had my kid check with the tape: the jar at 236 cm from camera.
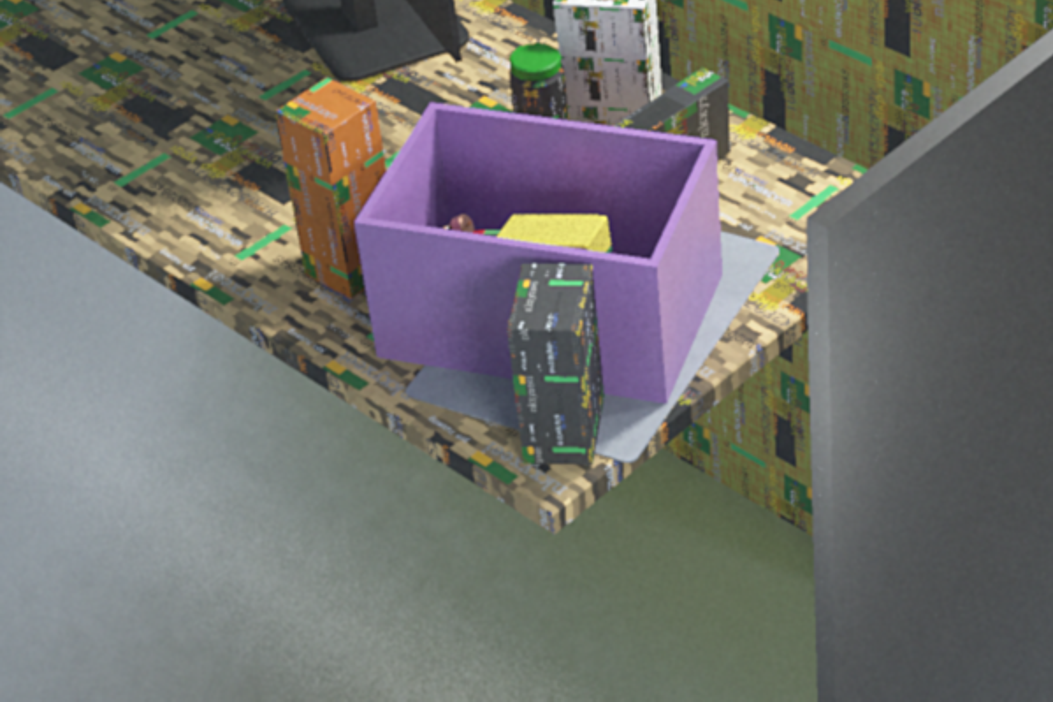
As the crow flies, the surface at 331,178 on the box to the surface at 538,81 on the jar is 28 cm.
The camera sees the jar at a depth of 236 cm.
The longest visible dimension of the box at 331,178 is 20 cm.
